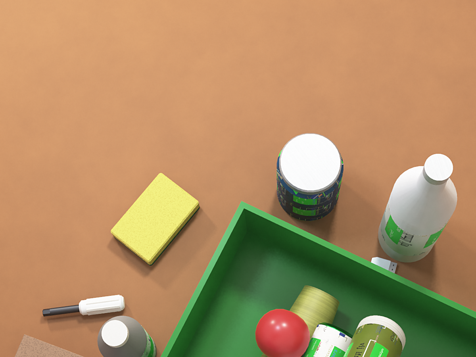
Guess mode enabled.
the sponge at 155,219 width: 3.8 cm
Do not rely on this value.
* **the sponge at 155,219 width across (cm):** 7.2
